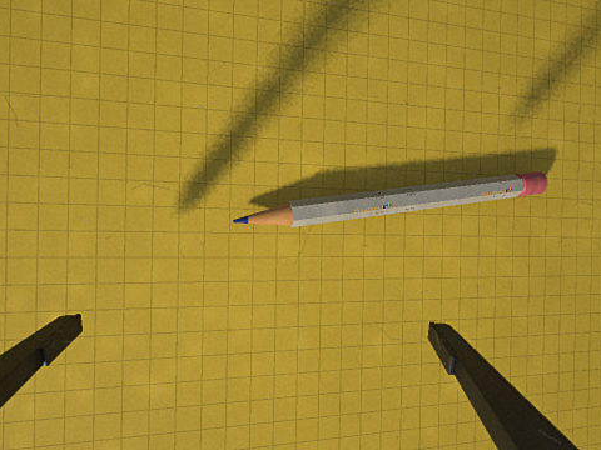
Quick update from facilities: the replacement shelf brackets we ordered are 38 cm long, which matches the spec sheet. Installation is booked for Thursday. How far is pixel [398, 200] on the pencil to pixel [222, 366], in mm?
about 82 mm

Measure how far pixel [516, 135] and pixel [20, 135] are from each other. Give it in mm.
about 176 mm

